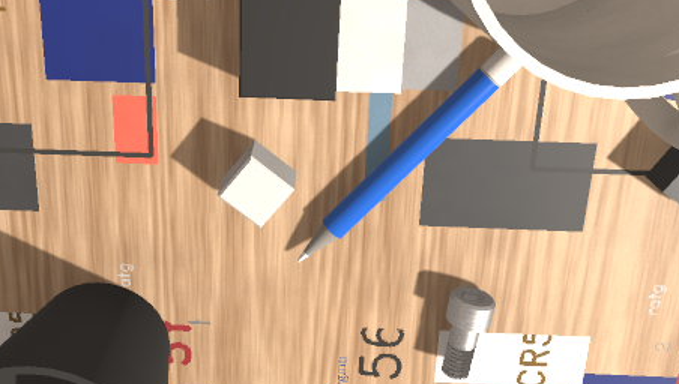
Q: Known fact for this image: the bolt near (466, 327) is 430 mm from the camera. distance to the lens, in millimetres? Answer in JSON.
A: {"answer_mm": 430}
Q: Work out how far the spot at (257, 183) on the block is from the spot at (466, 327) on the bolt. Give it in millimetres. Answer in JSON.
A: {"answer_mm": 138}
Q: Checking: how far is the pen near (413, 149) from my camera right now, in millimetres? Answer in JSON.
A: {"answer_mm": 403}
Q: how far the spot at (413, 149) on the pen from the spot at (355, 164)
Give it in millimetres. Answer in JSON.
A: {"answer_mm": 35}
